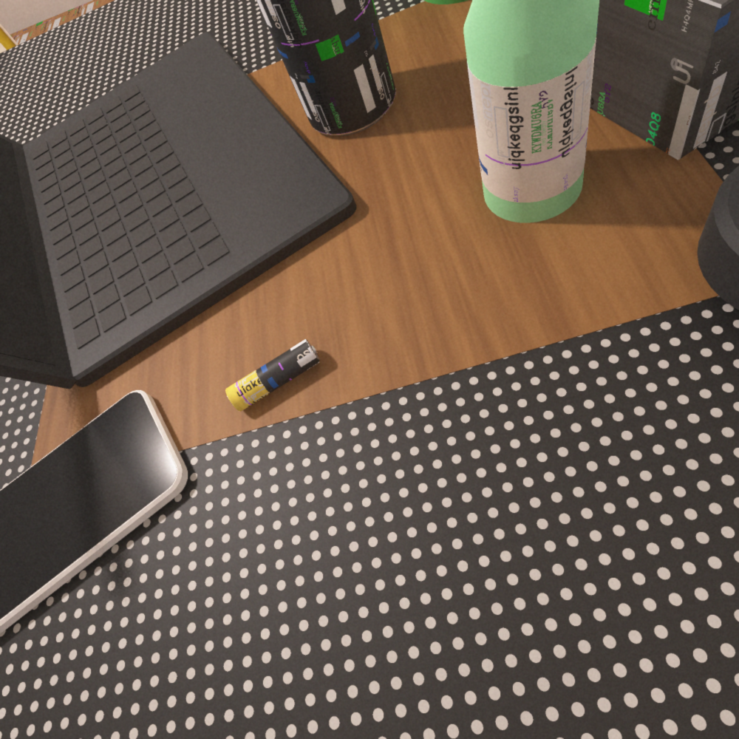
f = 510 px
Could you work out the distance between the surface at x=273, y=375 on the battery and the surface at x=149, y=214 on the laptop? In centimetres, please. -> 18.4cm
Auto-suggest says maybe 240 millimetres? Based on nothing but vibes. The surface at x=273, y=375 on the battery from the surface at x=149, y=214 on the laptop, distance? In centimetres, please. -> 18.4cm
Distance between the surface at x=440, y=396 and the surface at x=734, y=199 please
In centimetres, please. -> 14.7cm
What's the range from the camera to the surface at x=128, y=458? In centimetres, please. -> 26.9cm
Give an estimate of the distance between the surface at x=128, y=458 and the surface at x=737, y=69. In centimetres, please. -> 35.4cm
